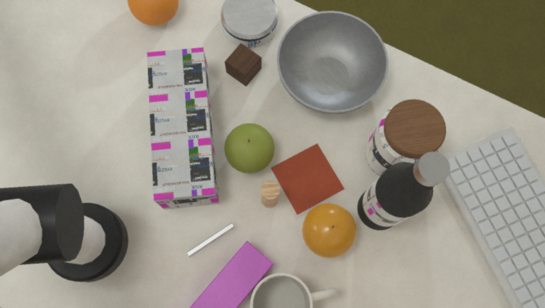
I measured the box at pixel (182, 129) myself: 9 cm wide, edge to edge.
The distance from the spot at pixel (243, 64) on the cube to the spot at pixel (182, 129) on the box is 15 cm.
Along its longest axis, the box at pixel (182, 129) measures 24 cm.
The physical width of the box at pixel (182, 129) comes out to 9 cm.
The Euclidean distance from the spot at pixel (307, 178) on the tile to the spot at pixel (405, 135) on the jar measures 18 cm.
